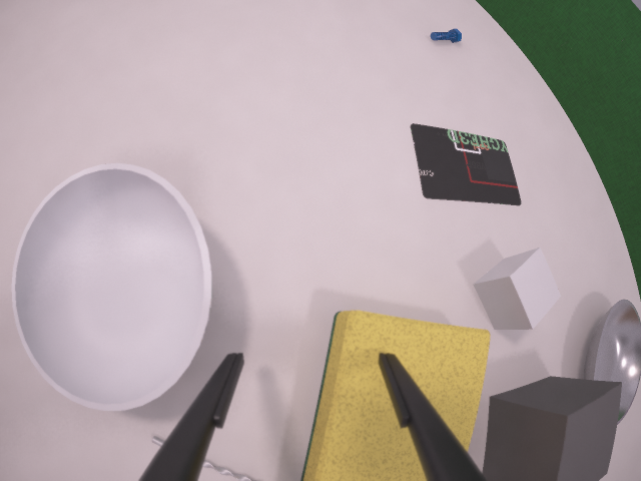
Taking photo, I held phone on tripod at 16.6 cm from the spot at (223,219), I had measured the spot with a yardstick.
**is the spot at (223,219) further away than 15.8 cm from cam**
Yes

